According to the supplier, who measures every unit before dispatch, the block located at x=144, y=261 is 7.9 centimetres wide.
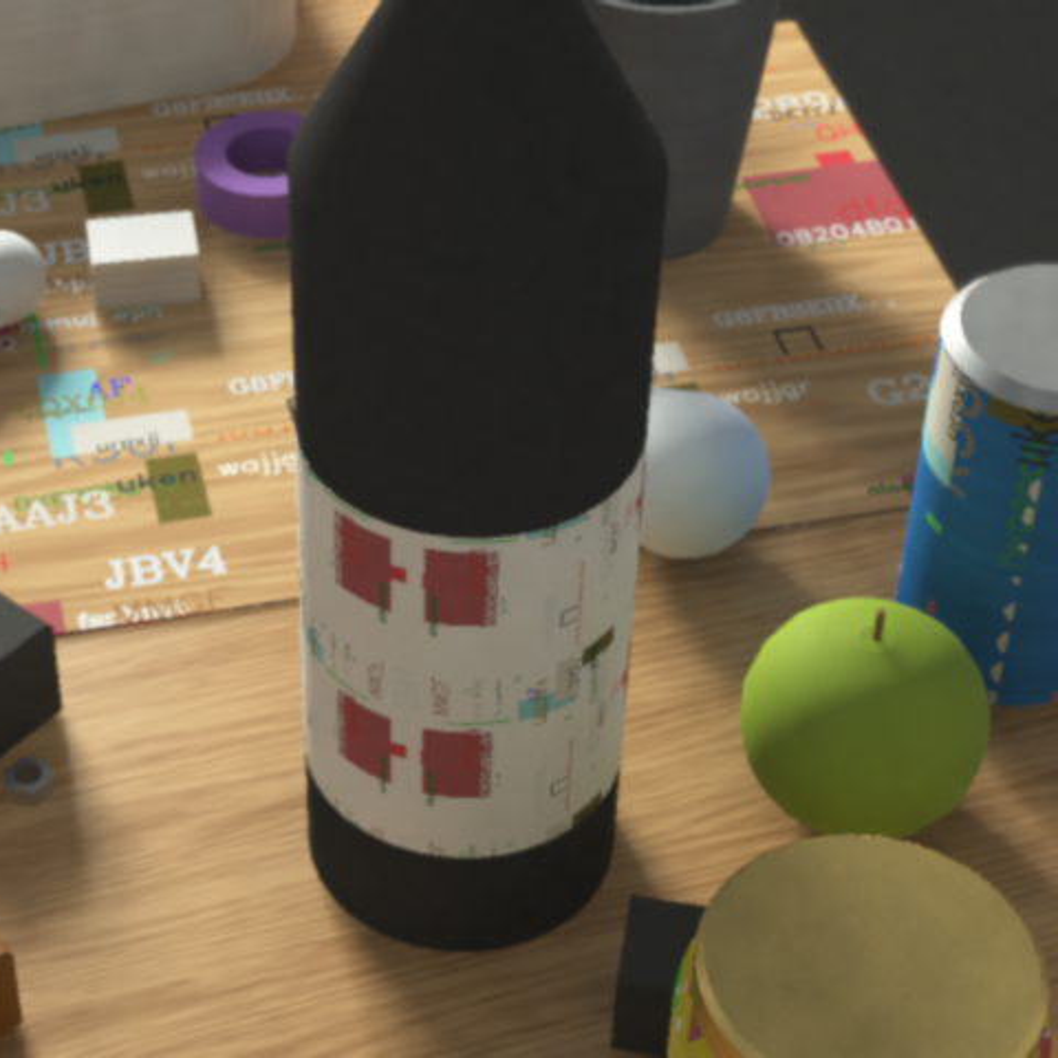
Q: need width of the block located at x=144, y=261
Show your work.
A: True span ≈ 7.9 cm (given)
So the width is 7.9 cm.
